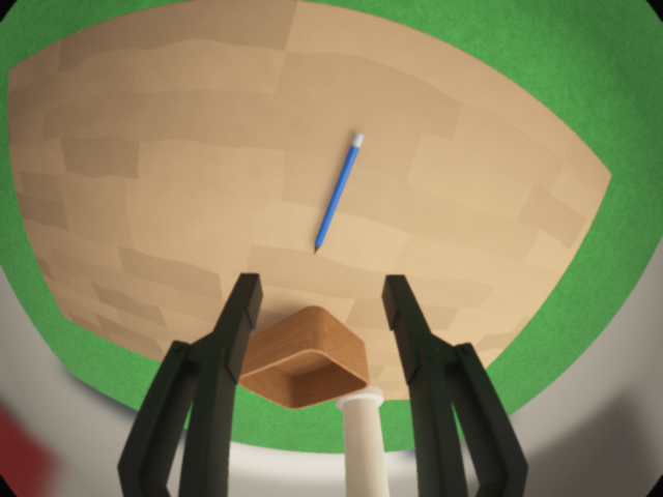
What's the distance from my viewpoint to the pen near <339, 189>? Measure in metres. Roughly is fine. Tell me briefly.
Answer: Relative to the camera, the pen near <339, 189> sits at a depth of 0.2 m.
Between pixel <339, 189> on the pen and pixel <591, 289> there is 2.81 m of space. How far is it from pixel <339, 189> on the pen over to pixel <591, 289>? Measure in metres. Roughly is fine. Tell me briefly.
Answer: The Euclidean distance from pixel <339, 189> on the pen to pixel <591, 289> measures 2.81 m.
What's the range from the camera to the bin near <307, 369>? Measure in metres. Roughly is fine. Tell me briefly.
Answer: The distance from the camera to the bin near <307, 369> is 0.35 m.
